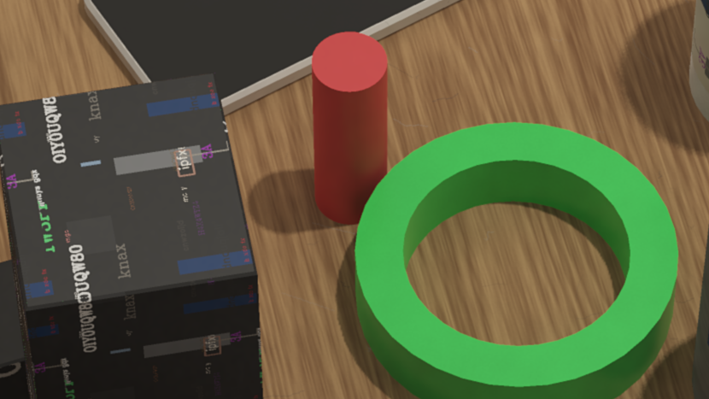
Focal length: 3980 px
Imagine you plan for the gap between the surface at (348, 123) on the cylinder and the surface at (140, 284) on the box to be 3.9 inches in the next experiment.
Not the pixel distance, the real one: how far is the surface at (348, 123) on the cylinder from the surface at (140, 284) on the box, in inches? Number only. 9
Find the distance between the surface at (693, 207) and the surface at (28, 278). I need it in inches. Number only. 13.3
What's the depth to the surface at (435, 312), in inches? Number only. 52.9
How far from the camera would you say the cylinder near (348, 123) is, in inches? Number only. 51.9
